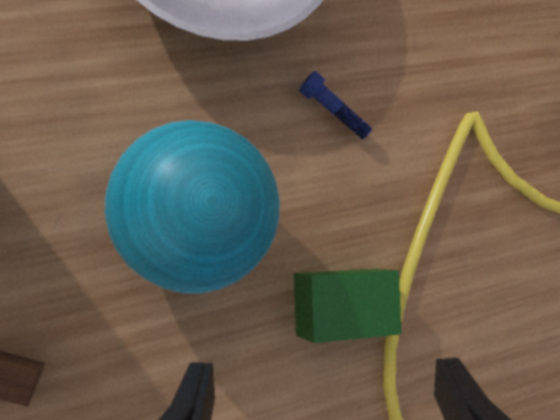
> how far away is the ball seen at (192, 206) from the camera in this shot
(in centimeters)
19.4 cm.
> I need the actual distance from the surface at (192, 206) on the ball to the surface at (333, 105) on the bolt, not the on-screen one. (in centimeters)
10.9 cm.
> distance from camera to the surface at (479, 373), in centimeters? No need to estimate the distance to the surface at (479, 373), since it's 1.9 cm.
About 30.5 cm, going by the photo. Is 1.9 cm a typo?
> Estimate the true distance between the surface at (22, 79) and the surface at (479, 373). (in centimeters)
26.1 cm.
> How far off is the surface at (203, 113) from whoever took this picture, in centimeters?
26.5 cm.
